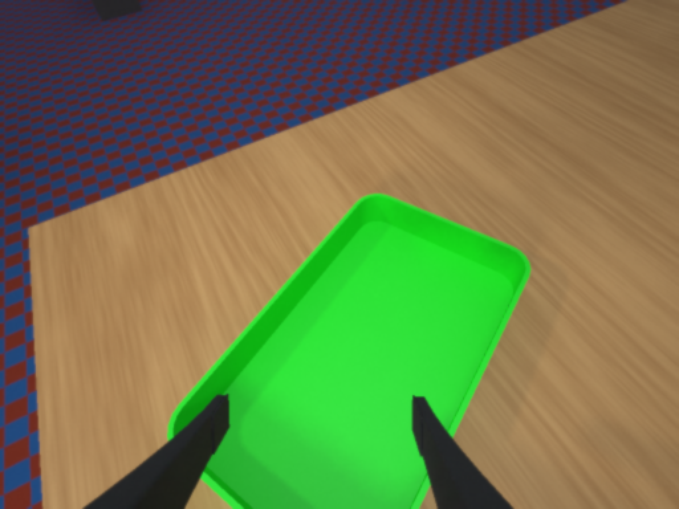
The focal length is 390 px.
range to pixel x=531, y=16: 199.1 cm.
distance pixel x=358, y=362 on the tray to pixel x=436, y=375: 4.8 cm.
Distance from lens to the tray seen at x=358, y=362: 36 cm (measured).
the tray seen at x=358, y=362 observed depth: 36 cm.
